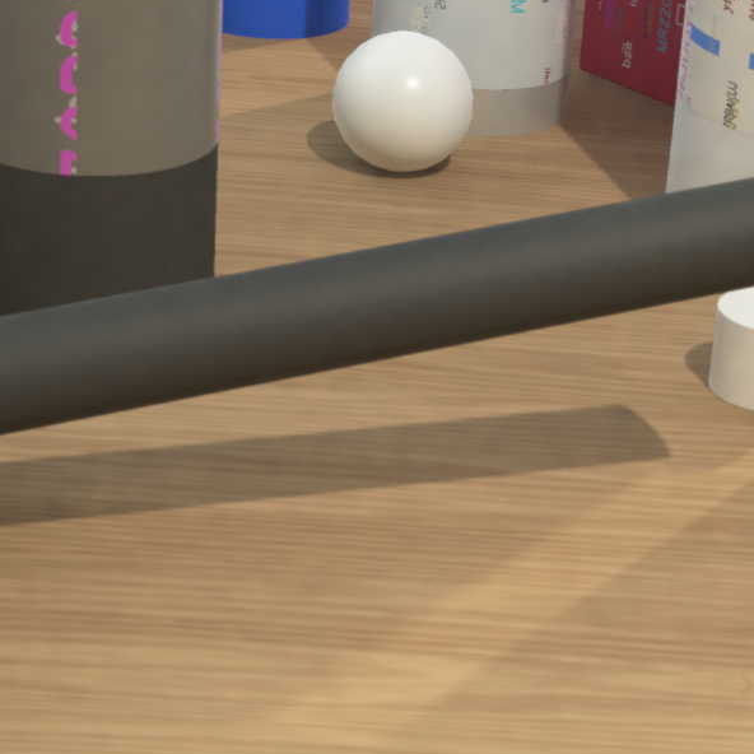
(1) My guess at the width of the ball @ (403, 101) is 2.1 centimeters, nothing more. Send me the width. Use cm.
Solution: 3.9 centimeters
